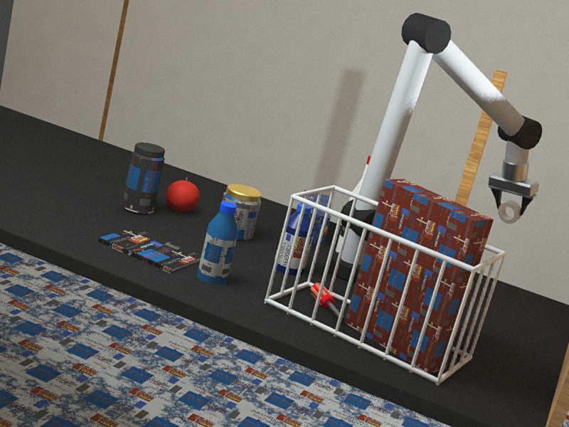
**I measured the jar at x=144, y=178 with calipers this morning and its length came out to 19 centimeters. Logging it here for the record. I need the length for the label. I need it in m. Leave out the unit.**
0.19

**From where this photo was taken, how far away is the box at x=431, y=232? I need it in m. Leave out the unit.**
1.9

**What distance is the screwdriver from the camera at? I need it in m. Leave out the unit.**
2.12

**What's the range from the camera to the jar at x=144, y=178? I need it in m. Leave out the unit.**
2.41

